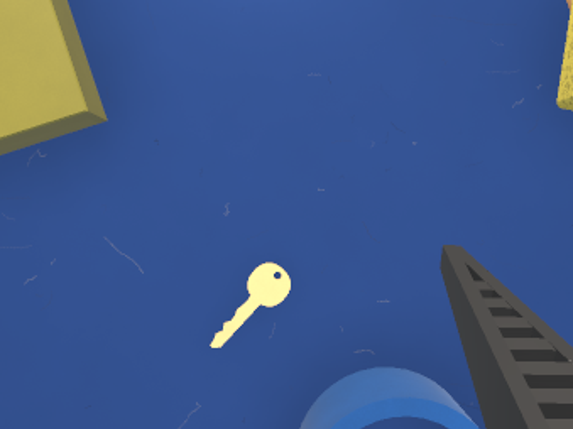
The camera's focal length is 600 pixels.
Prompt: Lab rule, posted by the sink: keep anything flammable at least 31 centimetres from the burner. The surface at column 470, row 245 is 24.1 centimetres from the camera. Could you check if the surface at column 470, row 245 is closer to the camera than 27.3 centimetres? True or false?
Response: true

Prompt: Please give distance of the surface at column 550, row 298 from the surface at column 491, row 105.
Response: 8.2 centimetres

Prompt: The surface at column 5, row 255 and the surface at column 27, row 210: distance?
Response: 2 centimetres

